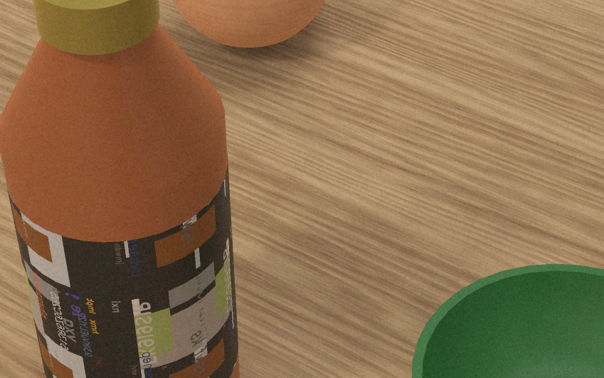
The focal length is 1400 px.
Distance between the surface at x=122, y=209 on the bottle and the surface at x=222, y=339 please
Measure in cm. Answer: ~7 cm
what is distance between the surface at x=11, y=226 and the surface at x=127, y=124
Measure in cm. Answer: ~16 cm
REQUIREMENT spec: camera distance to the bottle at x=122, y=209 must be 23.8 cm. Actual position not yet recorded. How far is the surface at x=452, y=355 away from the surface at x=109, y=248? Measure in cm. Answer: ~12 cm
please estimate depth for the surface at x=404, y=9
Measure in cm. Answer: ~57.7 cm
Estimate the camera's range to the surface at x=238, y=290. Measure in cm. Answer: ~46.1 cm
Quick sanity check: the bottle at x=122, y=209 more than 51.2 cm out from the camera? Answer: no
